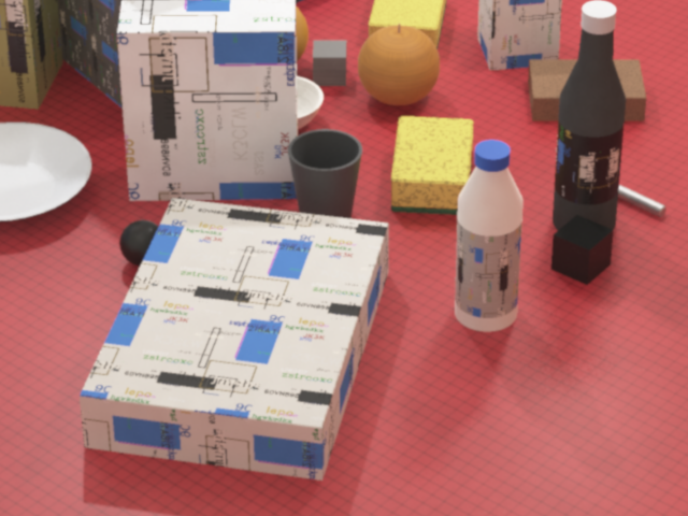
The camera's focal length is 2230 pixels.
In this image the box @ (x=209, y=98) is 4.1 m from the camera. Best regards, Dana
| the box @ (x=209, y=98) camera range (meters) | 4.1 |
